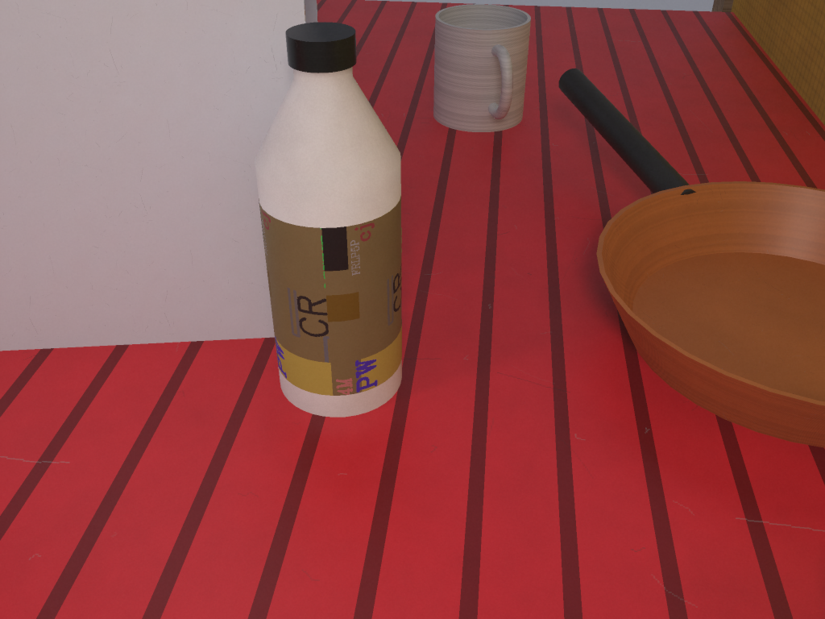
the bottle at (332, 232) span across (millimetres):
65
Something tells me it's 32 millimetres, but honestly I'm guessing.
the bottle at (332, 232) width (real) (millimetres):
65
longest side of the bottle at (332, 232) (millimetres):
195
